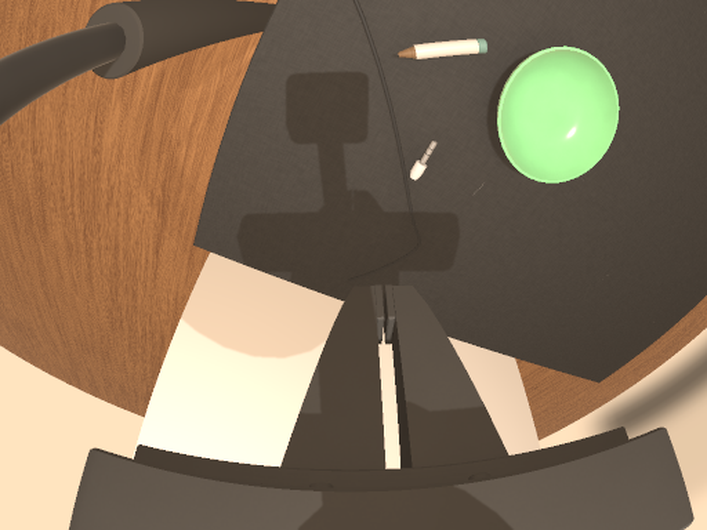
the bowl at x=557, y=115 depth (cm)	31.5
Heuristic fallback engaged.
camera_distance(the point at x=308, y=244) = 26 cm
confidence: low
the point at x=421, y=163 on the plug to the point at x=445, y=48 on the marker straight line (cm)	13.2
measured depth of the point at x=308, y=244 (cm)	45.3
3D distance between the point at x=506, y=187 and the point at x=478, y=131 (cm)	8.6
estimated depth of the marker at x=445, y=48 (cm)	27
